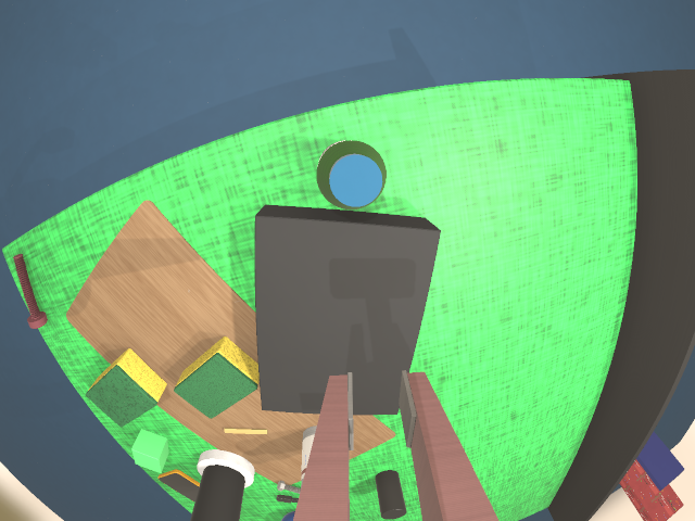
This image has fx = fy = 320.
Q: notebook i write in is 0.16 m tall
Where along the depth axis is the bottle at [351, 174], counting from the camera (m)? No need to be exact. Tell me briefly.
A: Estimated at 0.18 m.
